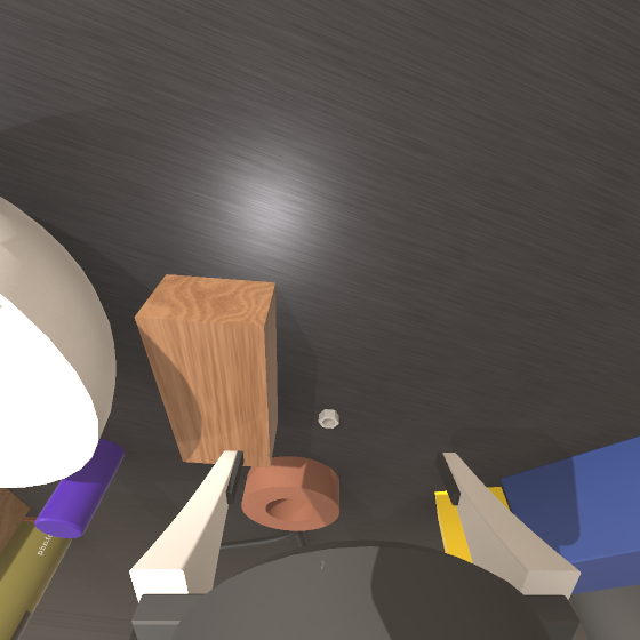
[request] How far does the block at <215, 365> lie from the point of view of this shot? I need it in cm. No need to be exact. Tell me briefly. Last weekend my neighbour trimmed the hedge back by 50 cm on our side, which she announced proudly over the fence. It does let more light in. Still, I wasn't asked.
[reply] Looks like 13 cm.
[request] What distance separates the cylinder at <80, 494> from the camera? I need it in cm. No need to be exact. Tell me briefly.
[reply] Maybe 19 cm.
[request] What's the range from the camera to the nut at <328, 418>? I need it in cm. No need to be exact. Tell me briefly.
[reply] Its depth is about 19 cm.
